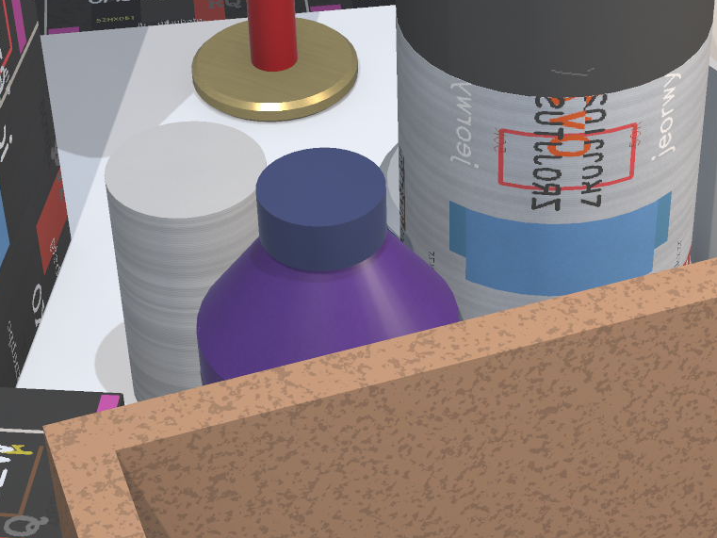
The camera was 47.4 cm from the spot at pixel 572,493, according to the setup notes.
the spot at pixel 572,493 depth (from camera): 47.4 cm.
